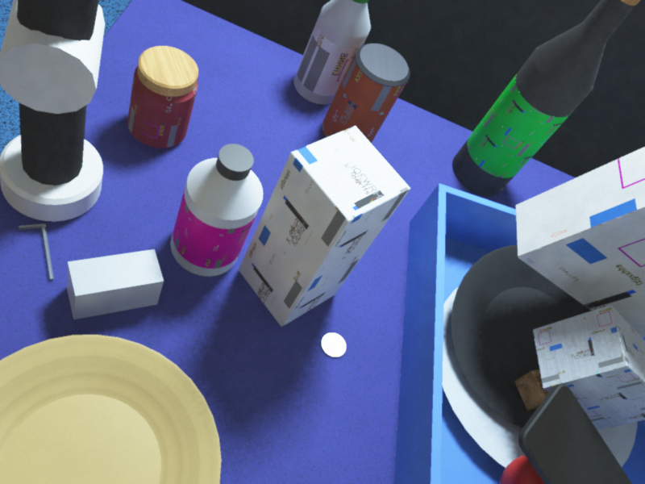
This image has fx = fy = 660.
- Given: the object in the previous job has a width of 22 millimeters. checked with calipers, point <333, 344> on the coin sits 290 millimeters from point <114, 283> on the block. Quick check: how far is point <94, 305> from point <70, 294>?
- 32 millimeters.
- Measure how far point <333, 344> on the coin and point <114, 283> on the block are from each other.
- 290 millimeters.
